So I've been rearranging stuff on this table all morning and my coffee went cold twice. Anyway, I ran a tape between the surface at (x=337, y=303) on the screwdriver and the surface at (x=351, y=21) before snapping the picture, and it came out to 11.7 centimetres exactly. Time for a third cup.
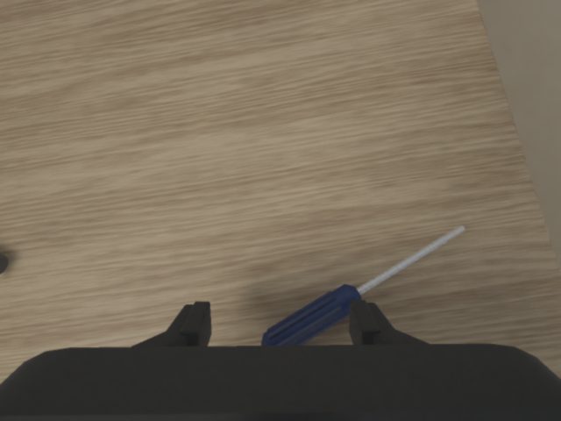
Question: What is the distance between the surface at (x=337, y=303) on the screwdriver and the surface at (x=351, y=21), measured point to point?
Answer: 11.7 centimetres

